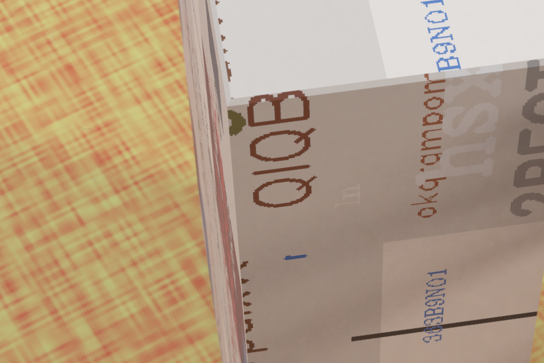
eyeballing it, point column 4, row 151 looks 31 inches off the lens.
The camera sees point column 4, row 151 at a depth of 26.5 inches.
